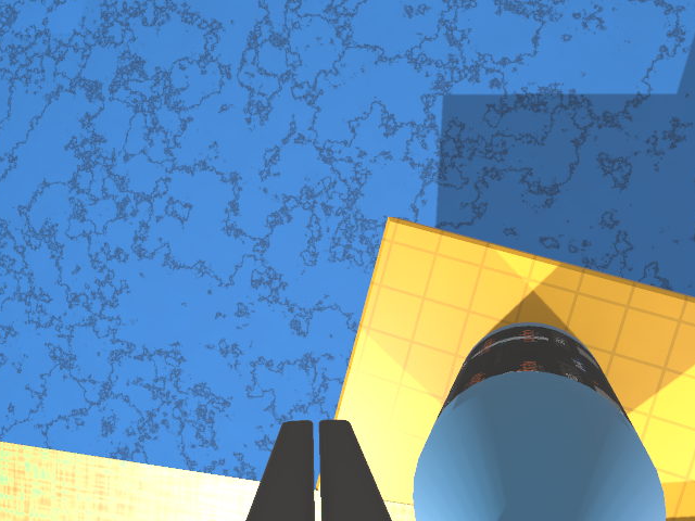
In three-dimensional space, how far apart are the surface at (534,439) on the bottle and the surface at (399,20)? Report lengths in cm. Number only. 115.1
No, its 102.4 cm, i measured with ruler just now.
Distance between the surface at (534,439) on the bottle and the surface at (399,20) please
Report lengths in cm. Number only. 102.4
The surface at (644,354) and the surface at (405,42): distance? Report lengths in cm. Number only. 88.8
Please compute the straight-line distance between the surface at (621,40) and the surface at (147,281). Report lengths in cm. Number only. 85
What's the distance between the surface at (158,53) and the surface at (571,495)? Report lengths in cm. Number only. 118.7
